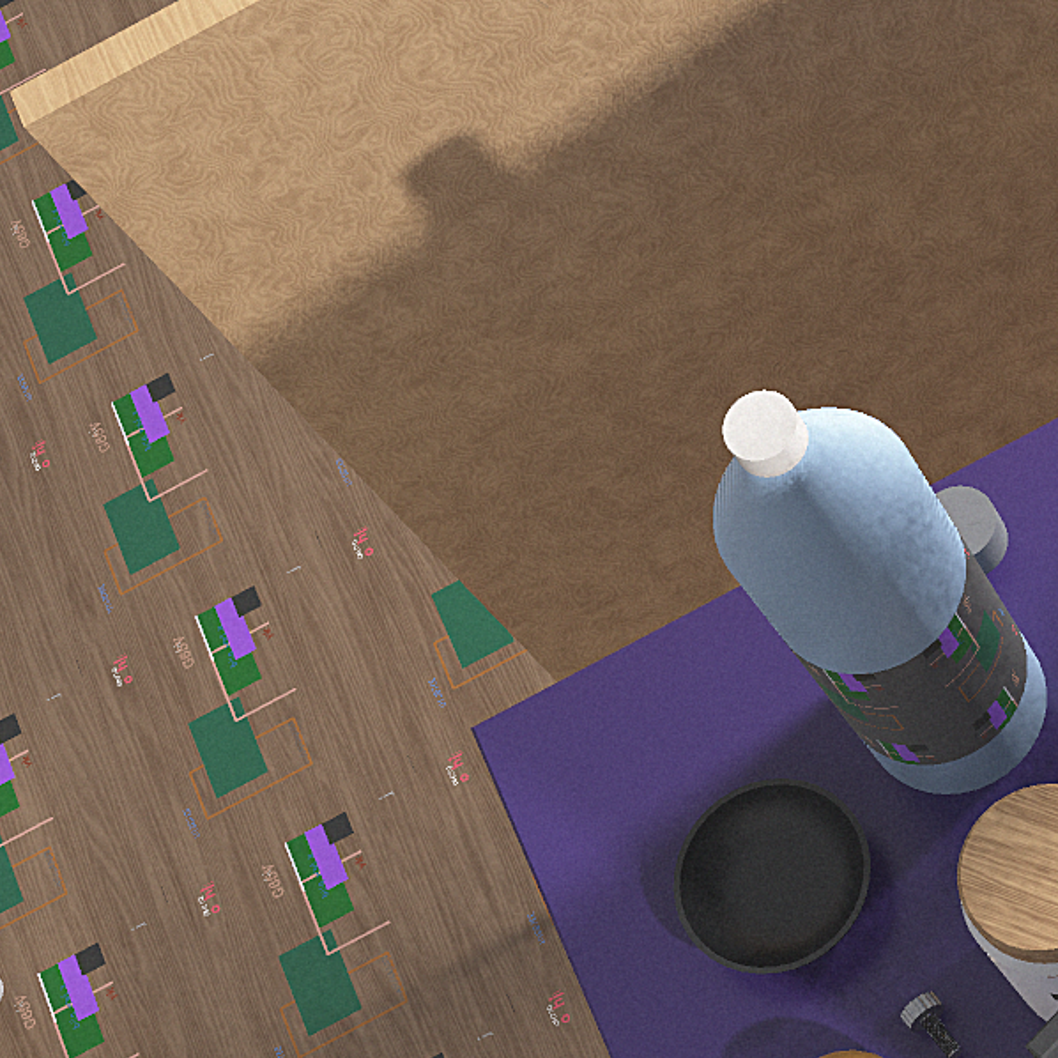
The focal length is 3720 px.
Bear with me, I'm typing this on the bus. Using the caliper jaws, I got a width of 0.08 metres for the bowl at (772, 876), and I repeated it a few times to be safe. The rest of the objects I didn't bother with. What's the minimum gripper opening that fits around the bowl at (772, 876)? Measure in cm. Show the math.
True span = 8.0 cm (as stated)
No estimate is needed, so the answer is 8.0 cm.
